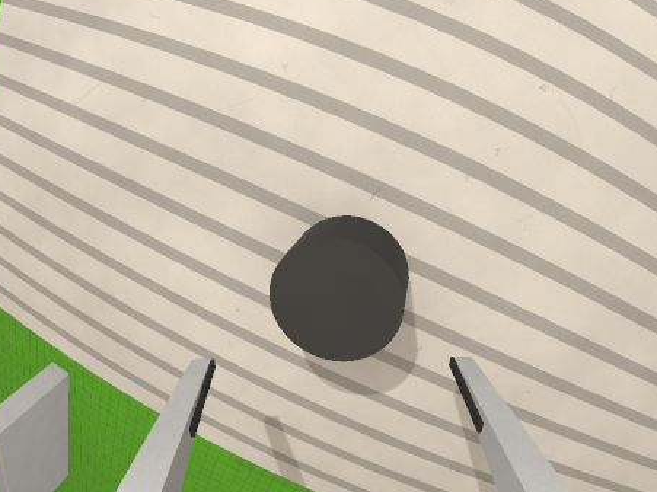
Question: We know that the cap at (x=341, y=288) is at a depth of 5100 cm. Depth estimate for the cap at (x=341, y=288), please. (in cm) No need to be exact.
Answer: I think there's been a mix-up: it looks like 17 cm, not 5100 cm.

